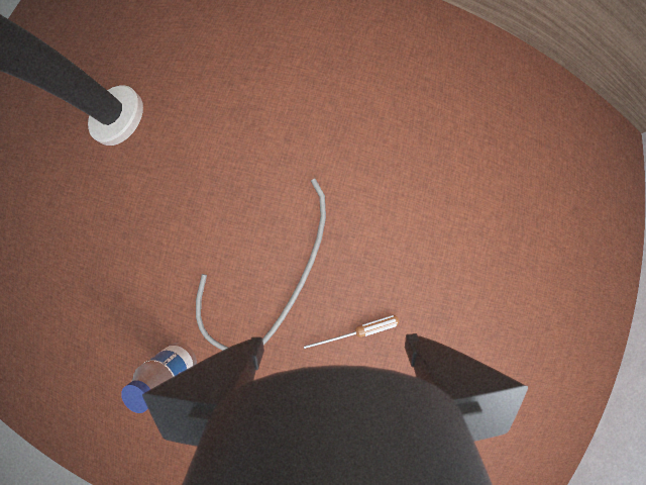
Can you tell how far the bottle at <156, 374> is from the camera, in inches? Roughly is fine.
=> 10 in
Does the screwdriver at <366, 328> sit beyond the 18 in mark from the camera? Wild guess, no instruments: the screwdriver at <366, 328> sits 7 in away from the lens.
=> nope
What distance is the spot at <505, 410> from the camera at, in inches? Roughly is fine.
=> 3 in
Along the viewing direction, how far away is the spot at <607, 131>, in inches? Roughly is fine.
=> 17 in
